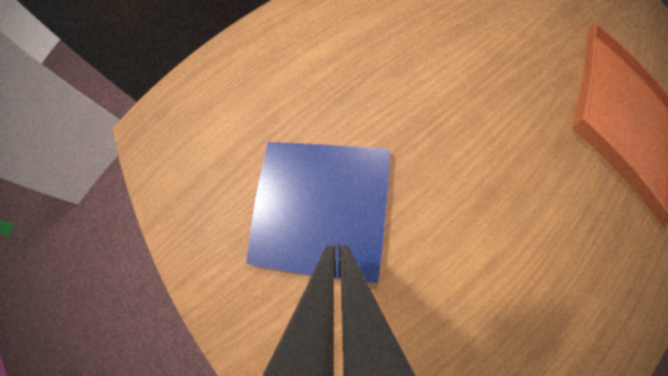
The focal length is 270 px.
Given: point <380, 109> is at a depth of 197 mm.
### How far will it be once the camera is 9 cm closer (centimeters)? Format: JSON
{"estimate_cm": 10.7}

